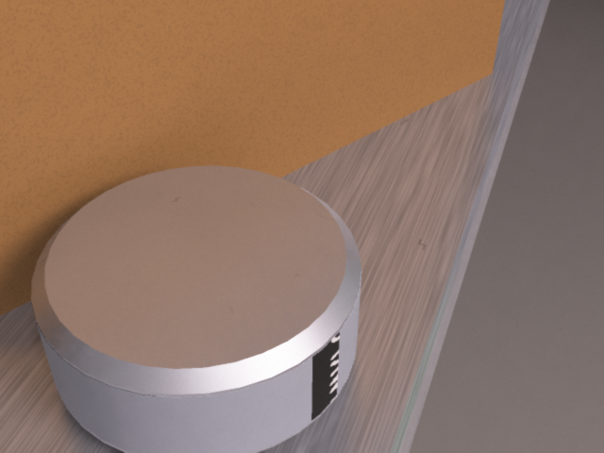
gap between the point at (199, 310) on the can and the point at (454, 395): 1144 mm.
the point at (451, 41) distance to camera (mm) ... 368
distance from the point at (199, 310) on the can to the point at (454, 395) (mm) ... 1144
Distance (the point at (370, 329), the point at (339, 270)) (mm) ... 44
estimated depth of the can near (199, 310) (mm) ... 226
